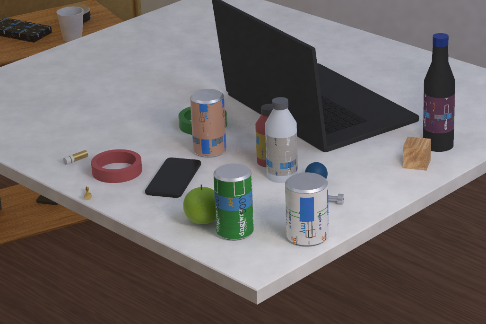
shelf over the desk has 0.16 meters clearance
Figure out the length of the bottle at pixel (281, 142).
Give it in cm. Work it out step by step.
Distance ≈ 265.2 cm
Opposite edges: (280, 97), (282, 182)
Apparent size = √((282 − 280)² + (182 − 97)²) = 85 px
Focal length ≈ 1420 px
Real size = distance × apparent size / focal length = 265.2 × 85 / 1420 = 15.9 cm
